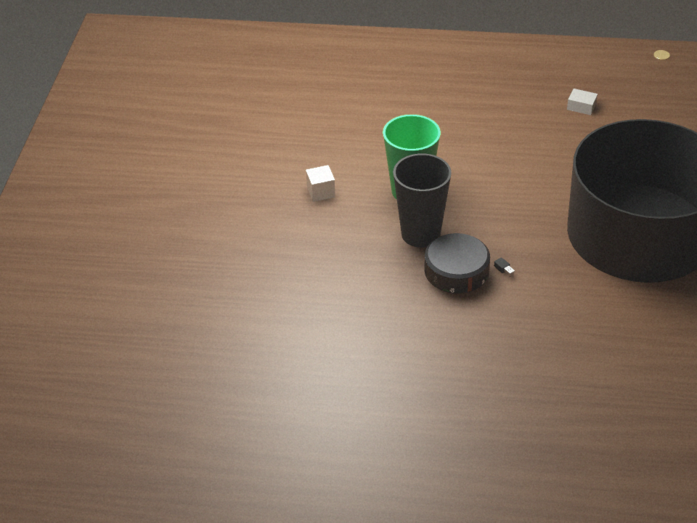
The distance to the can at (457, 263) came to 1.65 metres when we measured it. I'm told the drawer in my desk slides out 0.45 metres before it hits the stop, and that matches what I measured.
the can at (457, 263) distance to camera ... 1.65 metres
